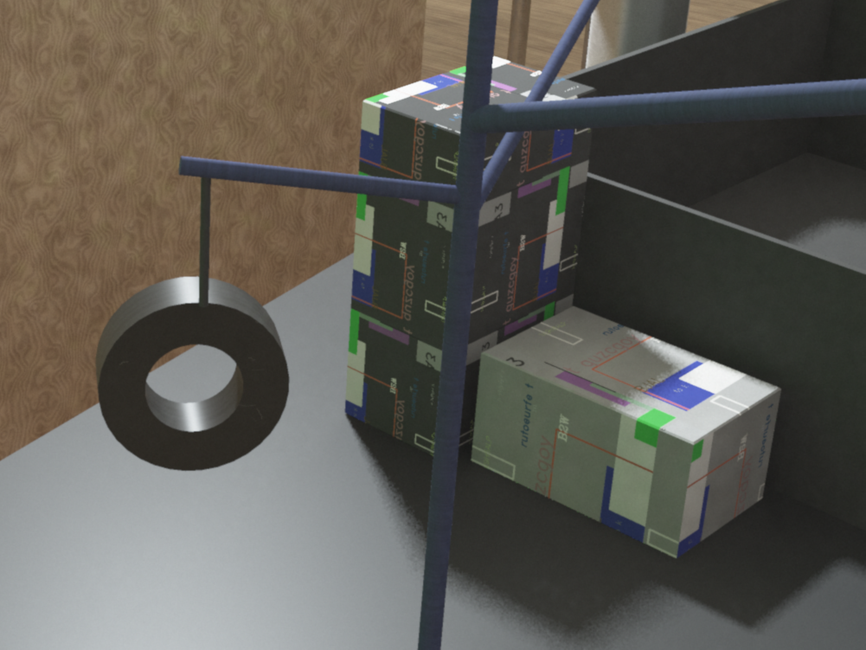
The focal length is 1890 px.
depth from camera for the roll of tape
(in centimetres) 62.3
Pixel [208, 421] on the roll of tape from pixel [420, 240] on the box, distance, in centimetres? 26.6
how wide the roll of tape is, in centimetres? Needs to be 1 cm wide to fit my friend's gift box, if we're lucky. 6.1
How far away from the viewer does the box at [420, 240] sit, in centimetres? 86.3
